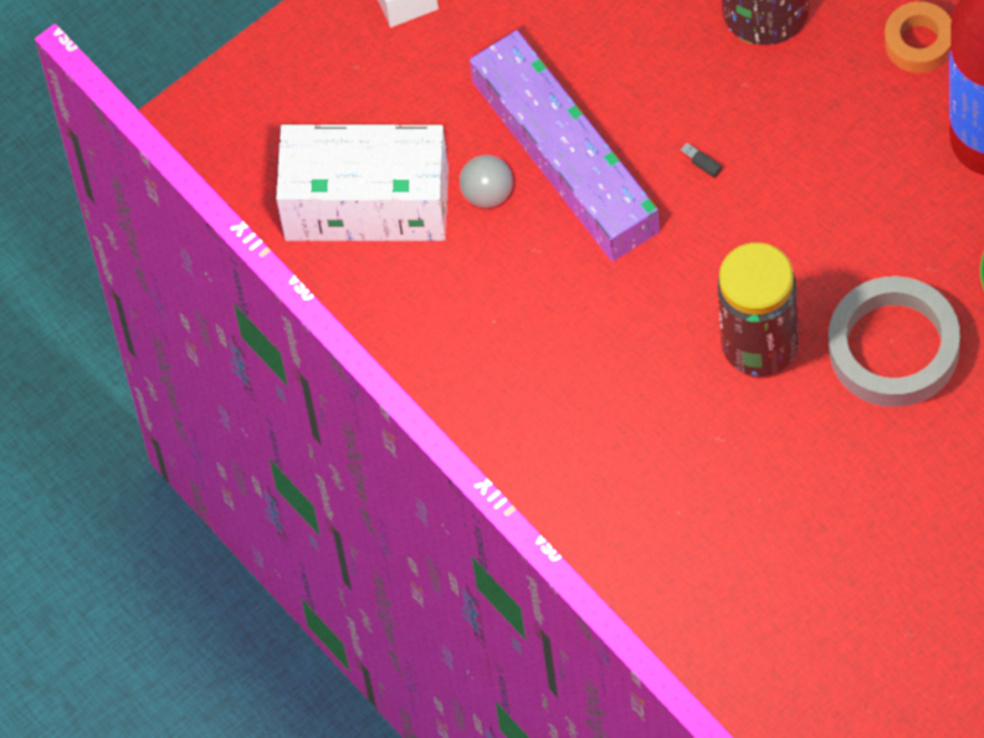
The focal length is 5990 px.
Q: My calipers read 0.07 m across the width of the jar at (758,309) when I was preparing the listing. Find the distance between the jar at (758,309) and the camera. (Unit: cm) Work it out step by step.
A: Physical size ~ 7.0 cm (your figure)
Endpoints: (720, 311), (797, 306)
Apparent size = sqrt((797 - 720)**2 + (311 - 306)**2) = 77 px
Depth = focal length * physical size / apparent size = 5990 * 7.0 / 77 = 544.5 cm
